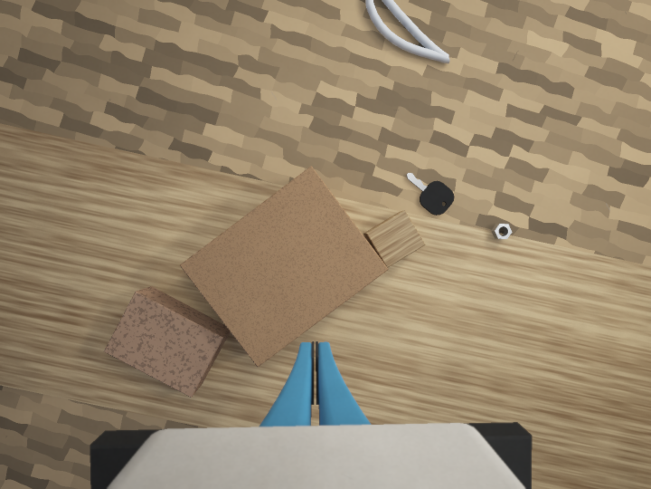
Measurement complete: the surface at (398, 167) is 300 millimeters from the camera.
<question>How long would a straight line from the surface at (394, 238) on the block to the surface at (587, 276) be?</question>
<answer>176 millimeters</answer>
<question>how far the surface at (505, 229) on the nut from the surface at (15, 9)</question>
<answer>451 millimeters</answer>
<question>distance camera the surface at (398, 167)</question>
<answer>300 millimeters</answer>
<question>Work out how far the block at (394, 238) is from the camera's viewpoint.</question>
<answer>279 millimeters</answer>
